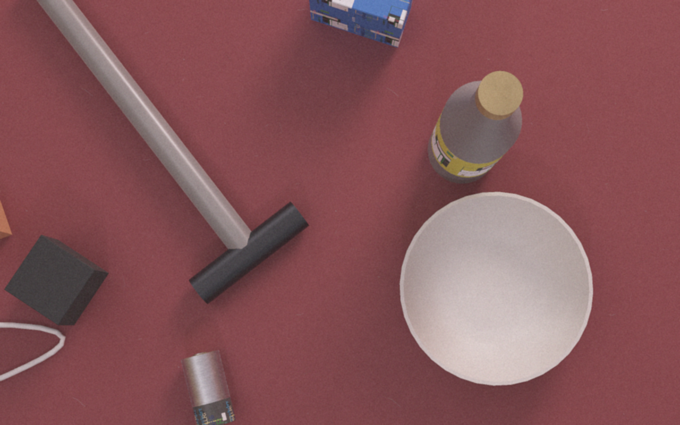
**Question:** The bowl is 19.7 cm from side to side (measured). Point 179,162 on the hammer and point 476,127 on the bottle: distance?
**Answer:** 34.5 cm.

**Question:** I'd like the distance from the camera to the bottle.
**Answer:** 94 cm.

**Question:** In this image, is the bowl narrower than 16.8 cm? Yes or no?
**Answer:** No.

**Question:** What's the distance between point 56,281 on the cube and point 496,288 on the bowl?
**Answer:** 45.7 cm.

